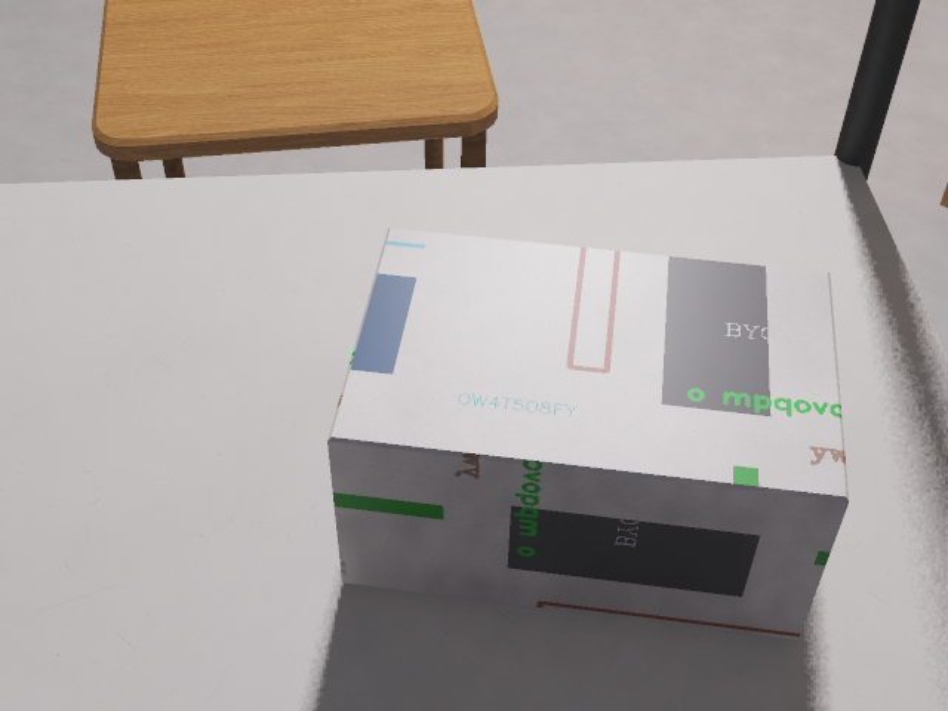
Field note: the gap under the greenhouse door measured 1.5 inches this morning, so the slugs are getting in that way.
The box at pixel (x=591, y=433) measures 4.7 inches across.
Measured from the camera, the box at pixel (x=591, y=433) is 11.8 inches away.
